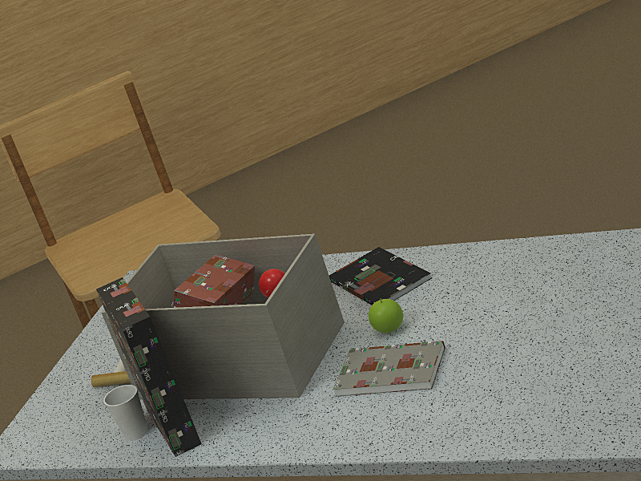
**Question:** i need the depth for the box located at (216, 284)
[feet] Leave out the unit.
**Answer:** 9.6

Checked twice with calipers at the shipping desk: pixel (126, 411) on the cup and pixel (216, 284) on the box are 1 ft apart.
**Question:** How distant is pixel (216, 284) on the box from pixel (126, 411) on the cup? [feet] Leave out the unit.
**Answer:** 1

